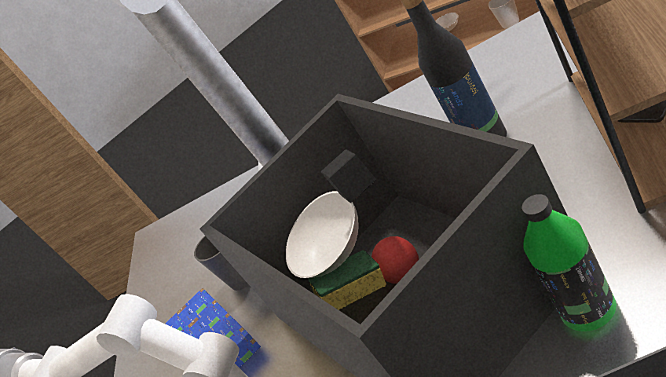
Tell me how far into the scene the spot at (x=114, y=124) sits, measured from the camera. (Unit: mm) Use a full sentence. The distance between the lens and the spot at (x=114, y=124) is 3883 millimeters.
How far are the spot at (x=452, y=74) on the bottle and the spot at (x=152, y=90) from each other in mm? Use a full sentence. As the crow flies, the spot at (x=452, y=74) on the bottle to the spot at (x=152, y=90) is 2976 millimeters.
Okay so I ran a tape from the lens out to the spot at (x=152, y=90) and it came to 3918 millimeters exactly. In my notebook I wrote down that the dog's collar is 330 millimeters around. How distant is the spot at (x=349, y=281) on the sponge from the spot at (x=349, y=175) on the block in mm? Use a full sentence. Between the spot at (x=349, y=175) on the block and the spot at (x=349, y=281) on the sponge, the distance is 149 millimeters.
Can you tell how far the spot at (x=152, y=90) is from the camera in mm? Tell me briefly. The spot at (x=152, y=90) sits 3918 millimeters from the camera.
